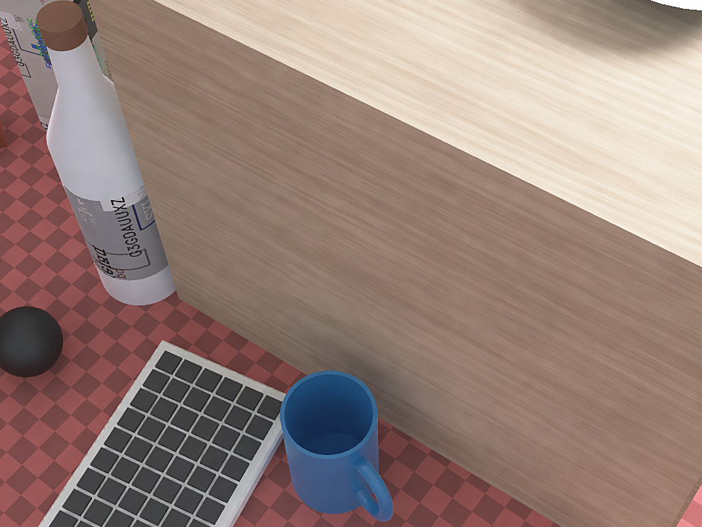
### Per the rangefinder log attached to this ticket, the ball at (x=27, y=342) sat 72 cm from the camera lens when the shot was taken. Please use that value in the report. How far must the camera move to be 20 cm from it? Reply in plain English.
It works out to 52 cm.

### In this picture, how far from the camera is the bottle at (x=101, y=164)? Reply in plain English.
Measured from the camera, the bottle at (x=101, y=164) is 65.5 cm away.

